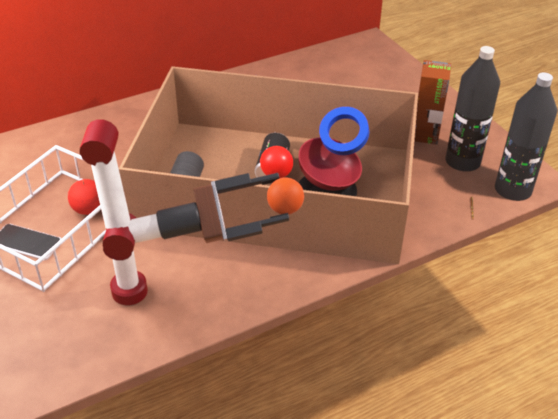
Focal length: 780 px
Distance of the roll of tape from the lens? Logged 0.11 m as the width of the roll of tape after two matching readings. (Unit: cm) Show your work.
Actual span = 11.0 cm (from the question)
Opposite edges: (319, 131), (368, 131)
Apparent span = 368 - 319 = 49 px
Distance from the camera = focal length * actual span / apparent span = 780 * 11.0 / 49 = 175.1 cm
